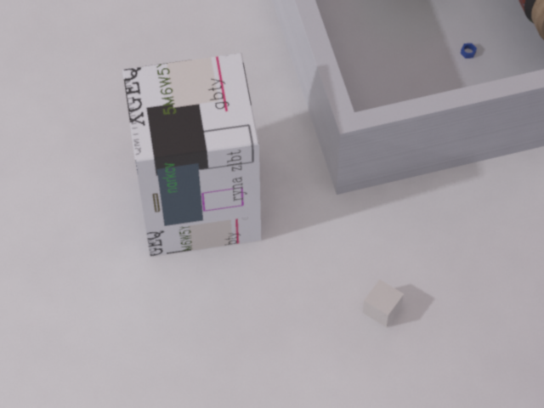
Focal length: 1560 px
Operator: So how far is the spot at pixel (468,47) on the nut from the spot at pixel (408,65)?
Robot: 4.4 cm
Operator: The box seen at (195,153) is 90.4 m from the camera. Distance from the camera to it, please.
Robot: 90.4 m can't be right. It looks like about 90.4 cm.
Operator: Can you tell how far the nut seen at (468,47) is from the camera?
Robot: About 107.8 cm from the camera.
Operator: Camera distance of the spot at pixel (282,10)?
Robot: 107 cm.
